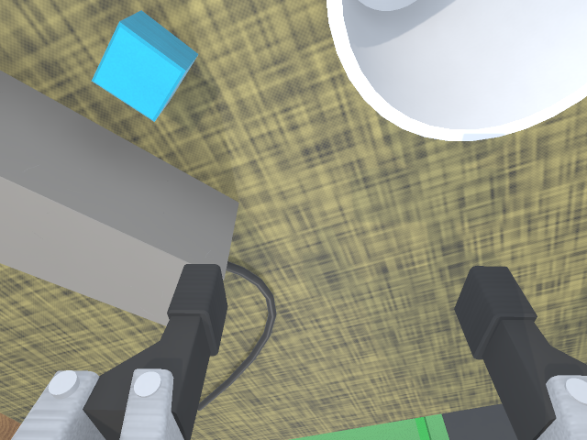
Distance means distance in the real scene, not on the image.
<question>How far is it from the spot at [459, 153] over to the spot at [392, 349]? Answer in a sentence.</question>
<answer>A straight line from the spot at [459, 153] to the spot at [392, 349] would be 19.5 centimeters long.</answer>
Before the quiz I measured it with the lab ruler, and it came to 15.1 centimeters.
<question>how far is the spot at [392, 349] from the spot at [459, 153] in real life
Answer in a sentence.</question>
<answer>The Euclidean distance from the spot at [459, 153] to the spot at [392, 349] measures 15.1 centimeters.</answer>
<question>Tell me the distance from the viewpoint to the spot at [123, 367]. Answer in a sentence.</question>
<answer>Relative to the camera, the spot at [123, 367] sits at a depth of 5.4 centimeters.</answer>
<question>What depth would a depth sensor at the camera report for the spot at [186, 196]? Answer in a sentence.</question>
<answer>The camera depth at the spot at [186, 196] is 15.5 centimeters.</answer>
